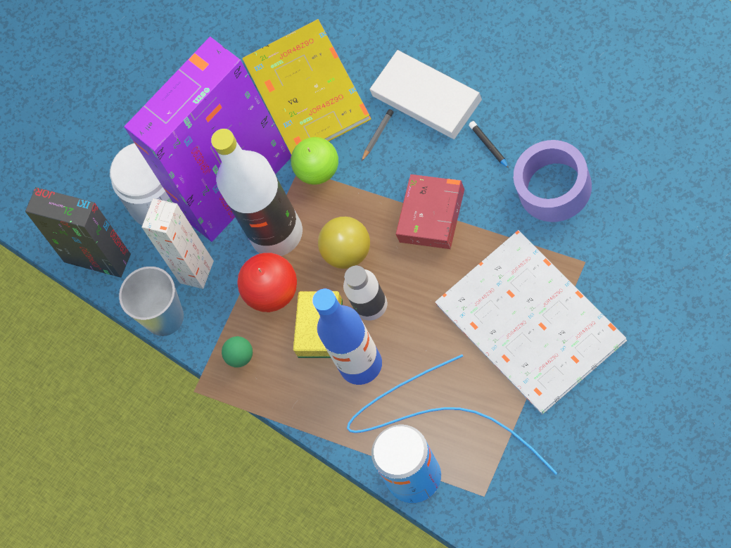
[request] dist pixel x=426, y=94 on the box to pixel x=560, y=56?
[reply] 0.6 feet
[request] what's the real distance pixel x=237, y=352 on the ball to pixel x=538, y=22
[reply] 2.1 feet
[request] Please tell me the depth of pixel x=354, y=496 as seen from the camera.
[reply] 14.1 feet
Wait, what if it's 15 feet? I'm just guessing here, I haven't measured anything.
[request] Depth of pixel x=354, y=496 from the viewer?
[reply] 14.1 feet
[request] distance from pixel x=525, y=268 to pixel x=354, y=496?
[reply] 2.4 feet
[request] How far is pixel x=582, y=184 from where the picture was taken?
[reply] 12 feet
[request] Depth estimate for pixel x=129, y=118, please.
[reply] 12.8 feet
